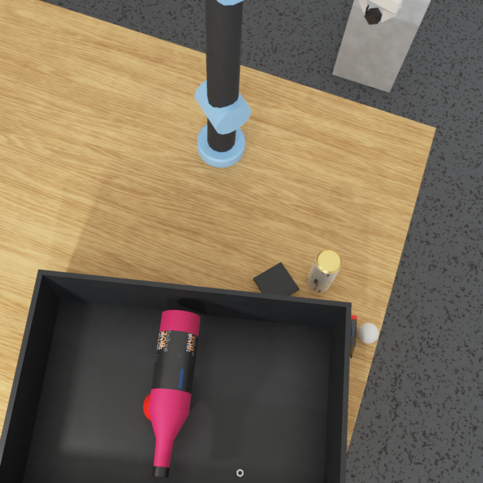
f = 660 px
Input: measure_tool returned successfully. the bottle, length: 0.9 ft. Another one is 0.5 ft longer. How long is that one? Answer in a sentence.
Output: It works out to 1.4 ft.
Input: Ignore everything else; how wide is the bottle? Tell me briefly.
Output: 0.2 ft wide.
